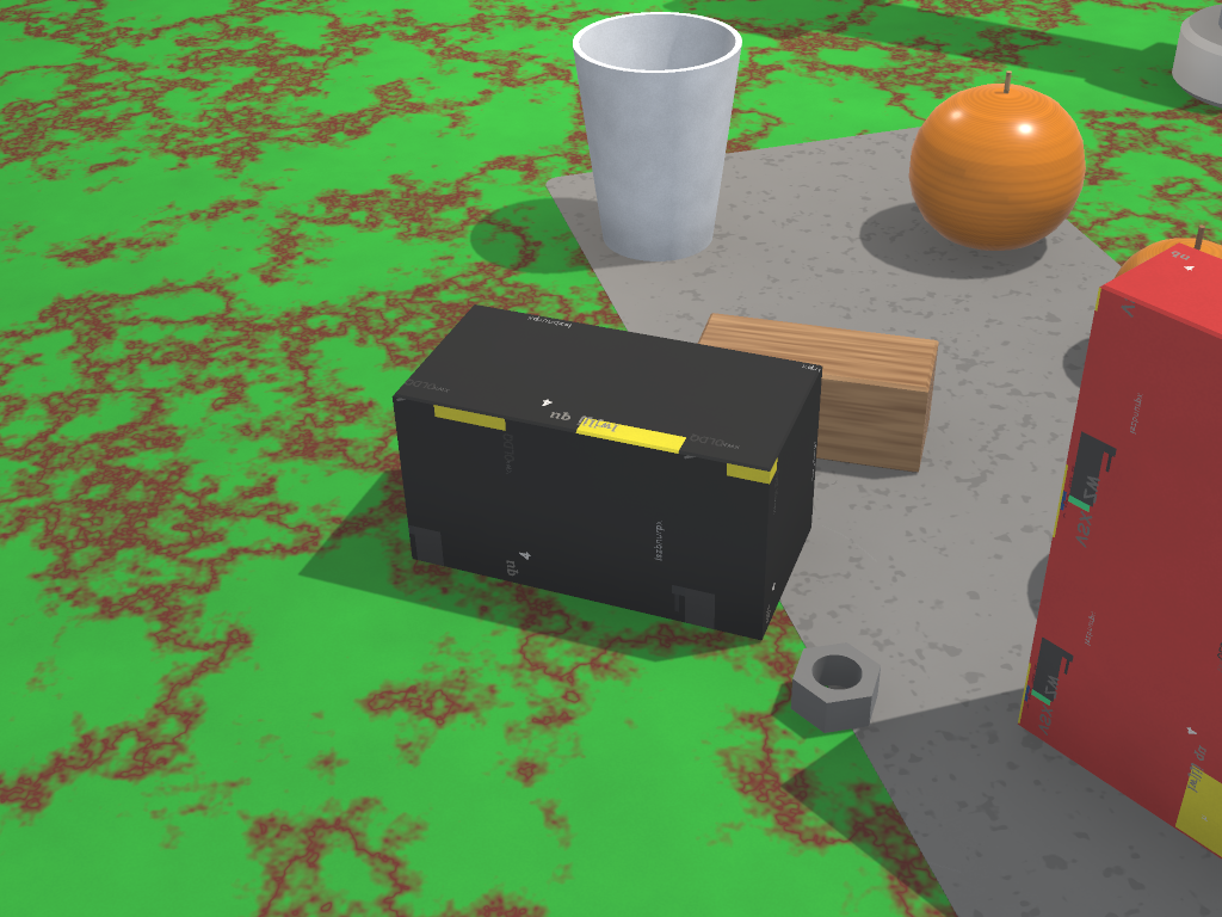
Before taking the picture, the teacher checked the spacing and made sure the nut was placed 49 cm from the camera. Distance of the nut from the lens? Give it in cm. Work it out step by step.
Depth ≈ 49.0 cm (your figure)
Answer: 49.0 cm
